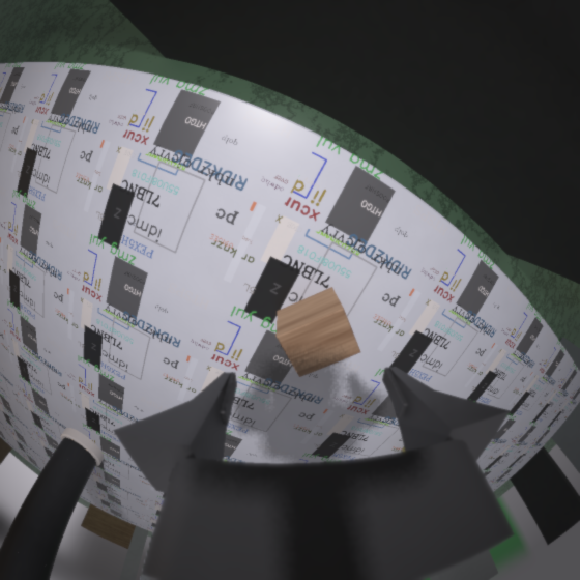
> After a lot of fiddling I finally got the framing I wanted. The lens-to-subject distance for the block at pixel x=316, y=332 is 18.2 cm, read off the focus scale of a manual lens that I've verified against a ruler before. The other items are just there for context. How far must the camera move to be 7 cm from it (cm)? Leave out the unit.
11.2
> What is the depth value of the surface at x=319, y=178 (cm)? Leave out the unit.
19
